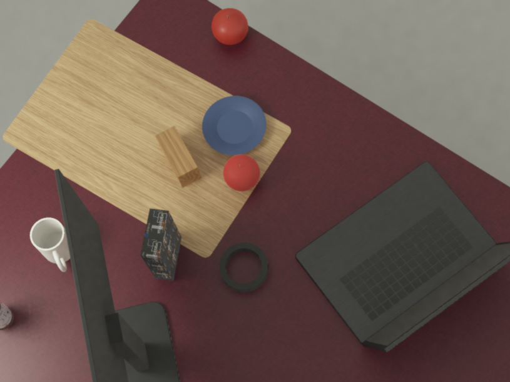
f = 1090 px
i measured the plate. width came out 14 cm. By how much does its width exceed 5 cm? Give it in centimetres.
9 cm
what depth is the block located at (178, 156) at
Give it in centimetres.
Around 231 cm
